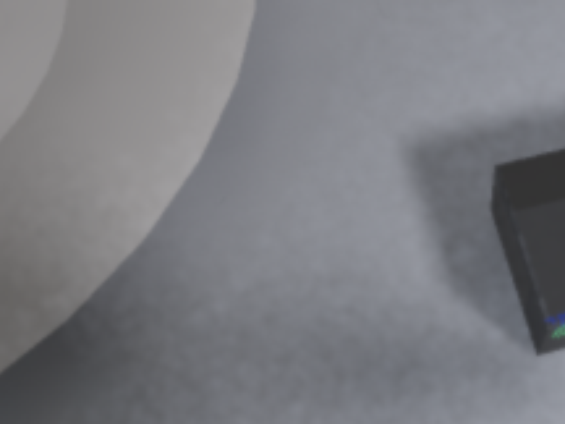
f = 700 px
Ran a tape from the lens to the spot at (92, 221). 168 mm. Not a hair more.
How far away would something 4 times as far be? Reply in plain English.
That would be 672 mm.
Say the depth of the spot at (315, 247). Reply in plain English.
167 mm.
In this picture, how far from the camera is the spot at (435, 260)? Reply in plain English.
The camera is 159 mm from the spot at (435, 260).
